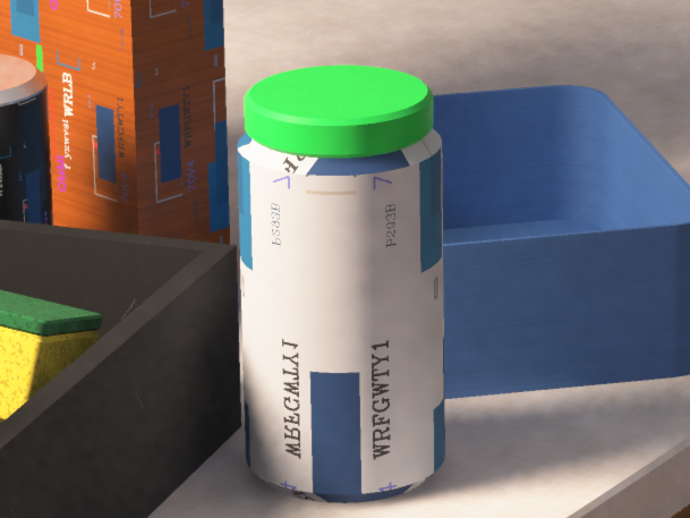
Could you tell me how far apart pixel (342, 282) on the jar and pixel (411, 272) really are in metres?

0.03

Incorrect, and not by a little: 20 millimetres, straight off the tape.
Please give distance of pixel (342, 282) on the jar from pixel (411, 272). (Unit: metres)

0.02

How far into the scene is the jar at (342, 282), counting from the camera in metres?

1.12

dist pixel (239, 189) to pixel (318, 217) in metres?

0.03

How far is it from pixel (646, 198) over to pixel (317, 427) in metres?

0.2

